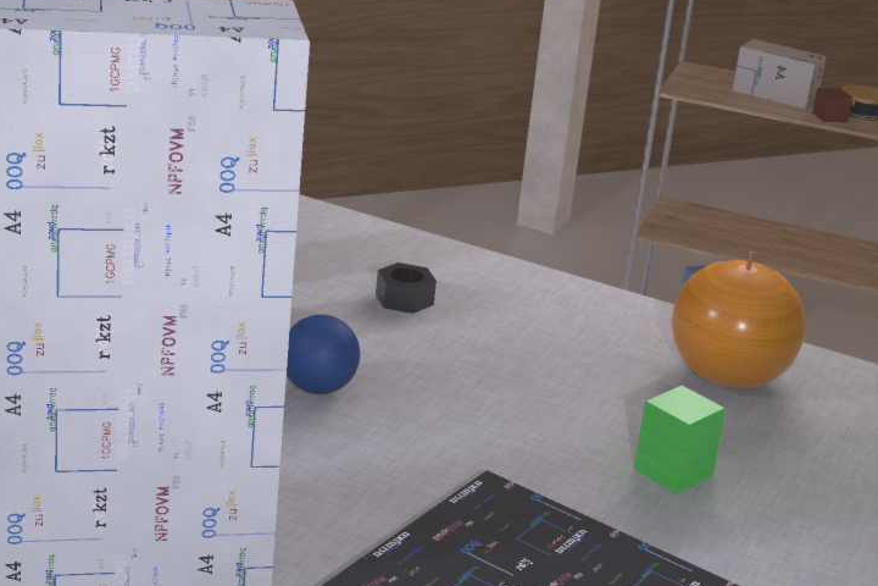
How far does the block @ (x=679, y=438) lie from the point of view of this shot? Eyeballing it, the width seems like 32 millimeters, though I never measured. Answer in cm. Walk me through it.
Real span ~ 4.0 cm
Edges: (640, 432), (717, 447)
Apparent span = sqrt((717 - 640)**2 + (447 - 432)**2) = 78 px
Focal length ~ 1640 px
Distance from the camera = focal length * real span / apparent span = 1640 * 4.0 / 78 = 84.1 cm
